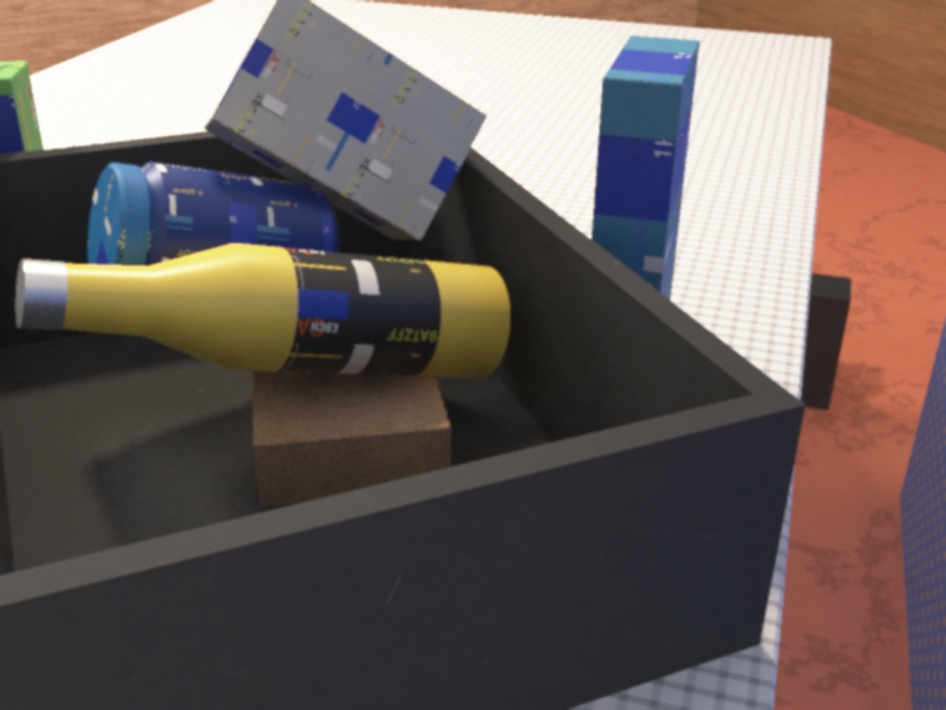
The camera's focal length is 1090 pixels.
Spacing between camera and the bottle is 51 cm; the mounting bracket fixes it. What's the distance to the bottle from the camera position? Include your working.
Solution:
Distance from the camera = 51.0 cm (as stated)
No estimate is needed, so the answer is 51.0 cm.
